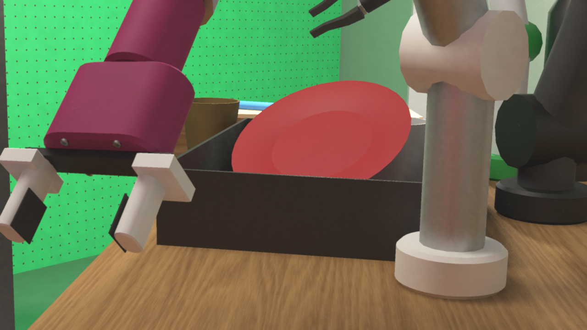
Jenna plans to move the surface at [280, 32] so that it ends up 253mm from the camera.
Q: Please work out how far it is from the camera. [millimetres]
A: Looks like 4666mm.
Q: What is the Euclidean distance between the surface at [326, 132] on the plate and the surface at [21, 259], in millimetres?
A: Roughly 2978mm in a straight line.
